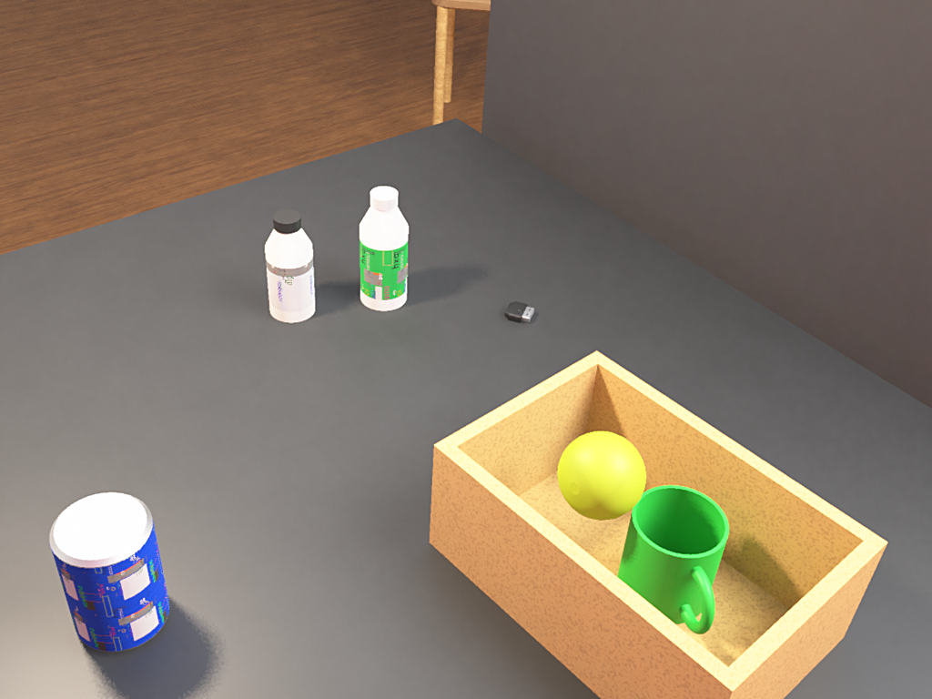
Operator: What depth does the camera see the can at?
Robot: 74.5 cm.
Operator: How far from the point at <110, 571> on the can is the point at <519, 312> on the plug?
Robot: 57.5 cm.
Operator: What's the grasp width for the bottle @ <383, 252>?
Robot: 5.2 cm.
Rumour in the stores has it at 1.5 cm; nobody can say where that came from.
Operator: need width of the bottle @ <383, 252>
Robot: 5.2 cm.
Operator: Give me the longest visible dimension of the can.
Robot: 12.5 cm.
